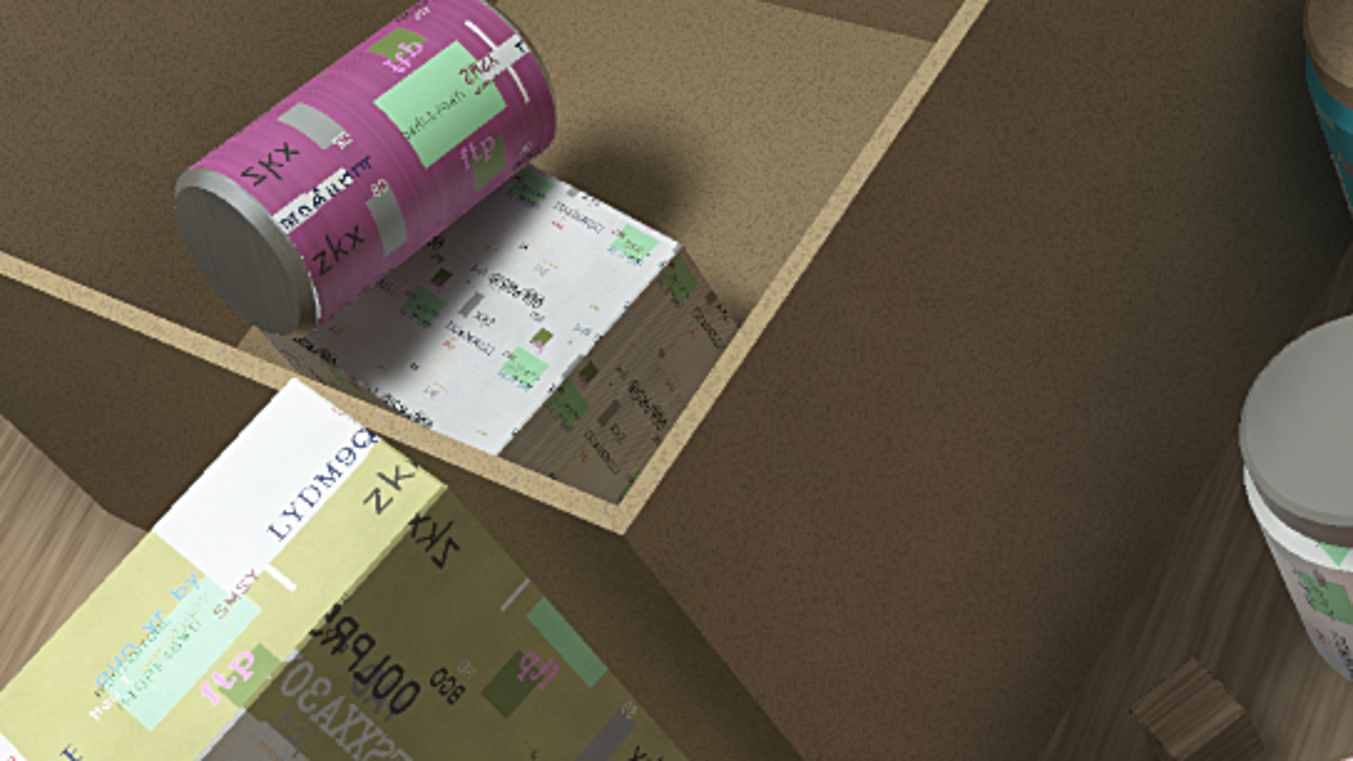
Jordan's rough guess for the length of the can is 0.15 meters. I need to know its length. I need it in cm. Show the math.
Distance: about 85.0 cm
Edges: (210, 280), (528, 41)
Size in the image = sqrt((528 - 210)^2 + (280 - 41)^2) = 398 px
Focal length: about 2560 px
True size = distance * size in the image / focal length = 85.0 * 398 / 2560 = 13.2 cm
